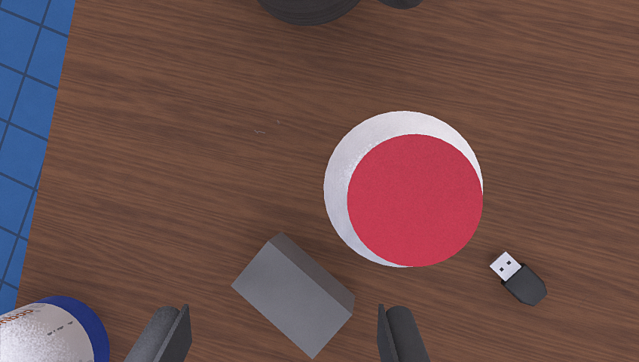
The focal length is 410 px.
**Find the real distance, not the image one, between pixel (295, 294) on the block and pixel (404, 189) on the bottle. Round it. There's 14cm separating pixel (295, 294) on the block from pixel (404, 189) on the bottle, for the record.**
14cm

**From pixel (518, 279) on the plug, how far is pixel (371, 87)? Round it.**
~13cm

